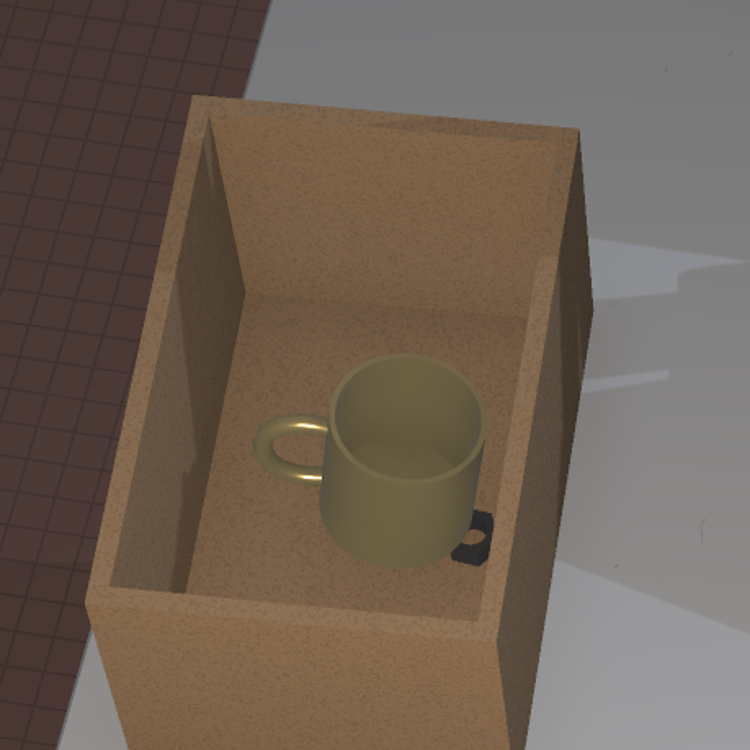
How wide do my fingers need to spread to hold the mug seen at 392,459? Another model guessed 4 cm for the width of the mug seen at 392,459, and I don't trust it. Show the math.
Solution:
Depth ≈ 226.0 cm
Edge pixels: (324, 520), (467, 380)
Apparent span = √((467 - 324)² + (520 - 380)²) = 200 px
Focal length ≈ 4380 px
Real span = depth × apparent span / focal length = 226.0 × 200 / 4380 = 10.3 cm
